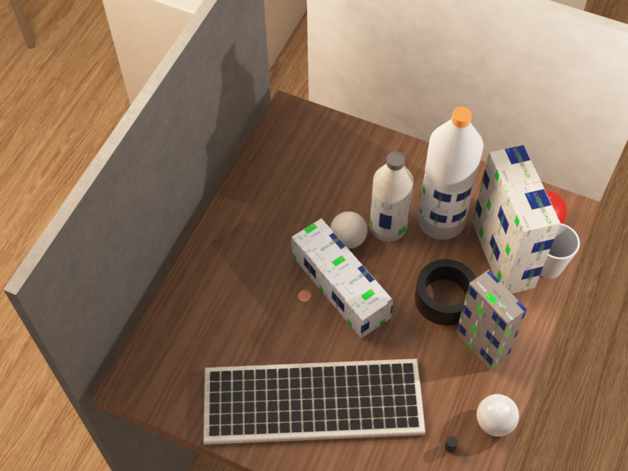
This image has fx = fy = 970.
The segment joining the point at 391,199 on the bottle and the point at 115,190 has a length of 47 centimeters.
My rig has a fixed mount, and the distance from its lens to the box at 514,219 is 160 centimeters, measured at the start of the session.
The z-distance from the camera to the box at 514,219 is 160 centimeters.
